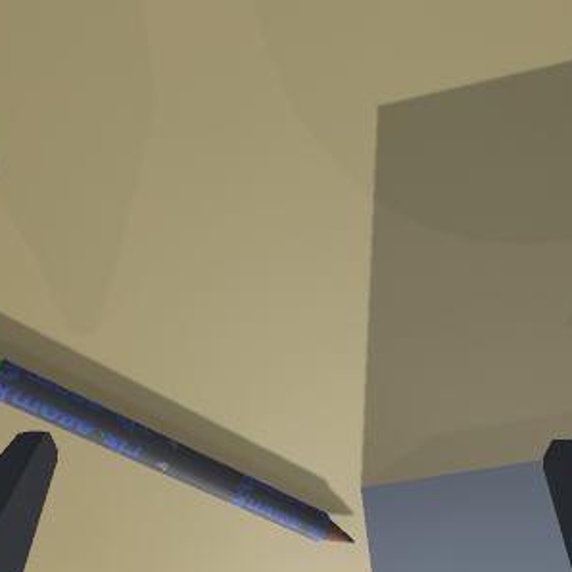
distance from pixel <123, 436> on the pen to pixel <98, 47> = 8.5cm
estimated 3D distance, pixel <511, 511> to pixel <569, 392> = 3.6cm
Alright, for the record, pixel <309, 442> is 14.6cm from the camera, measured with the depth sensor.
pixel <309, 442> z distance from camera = 14.6cm
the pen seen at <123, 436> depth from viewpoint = 13.3cm
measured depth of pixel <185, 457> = 14cm
